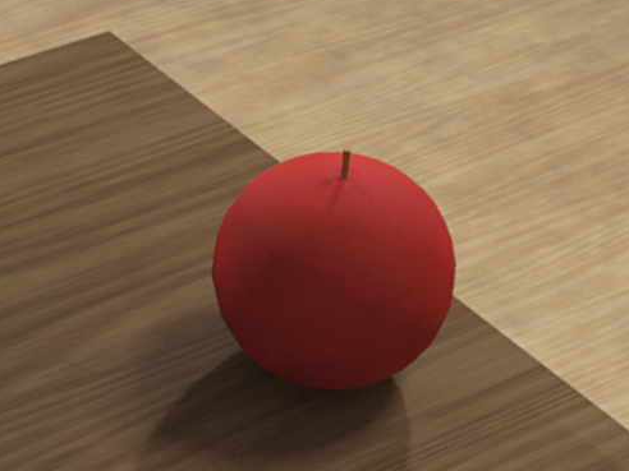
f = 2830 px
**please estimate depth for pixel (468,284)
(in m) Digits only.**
2.392

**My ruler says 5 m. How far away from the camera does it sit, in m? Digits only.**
5

